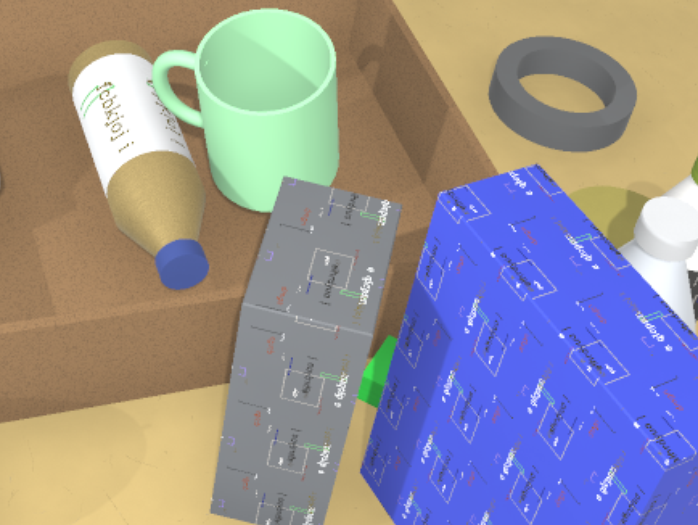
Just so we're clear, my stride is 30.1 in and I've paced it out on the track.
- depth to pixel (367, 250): 25.7 in.
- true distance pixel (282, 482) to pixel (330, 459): 1.4 in.
